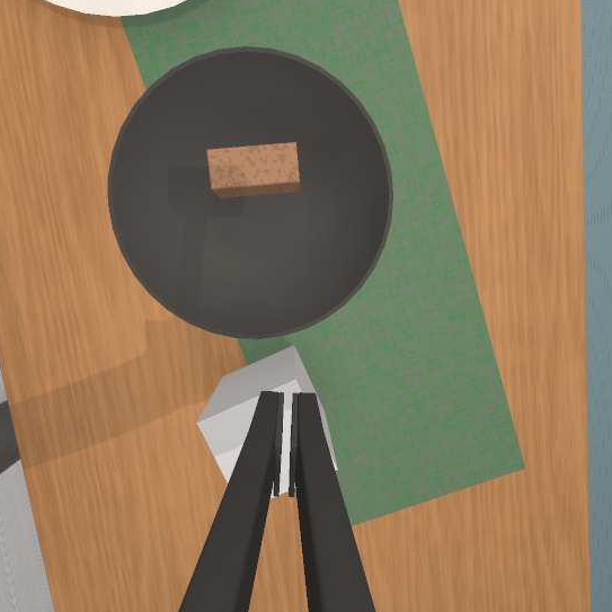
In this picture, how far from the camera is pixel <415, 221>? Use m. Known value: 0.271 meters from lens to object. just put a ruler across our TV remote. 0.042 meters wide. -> 0.271
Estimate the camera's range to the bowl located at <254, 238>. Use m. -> 0.264
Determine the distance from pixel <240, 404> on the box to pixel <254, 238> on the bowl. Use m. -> 0.119
